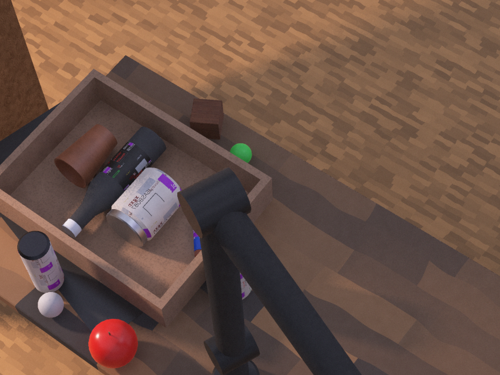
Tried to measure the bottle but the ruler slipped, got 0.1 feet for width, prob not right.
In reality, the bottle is 0.2 feet wide.
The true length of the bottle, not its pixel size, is 0.8 feet.
